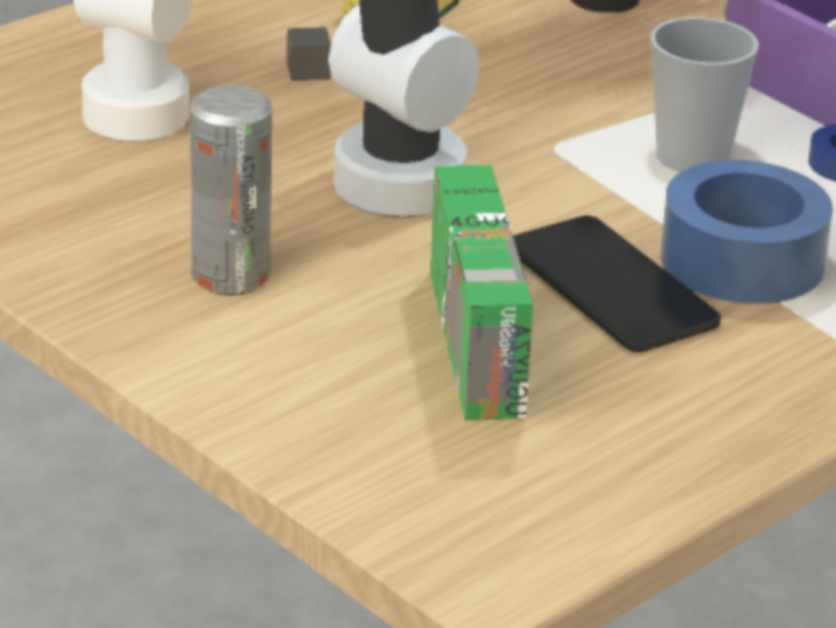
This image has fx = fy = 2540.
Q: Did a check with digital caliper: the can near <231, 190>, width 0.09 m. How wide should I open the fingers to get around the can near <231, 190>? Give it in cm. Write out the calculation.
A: Real size: about 9.0 cm (your figure)
No estimate is needed, so the answer is 9.0 cm.
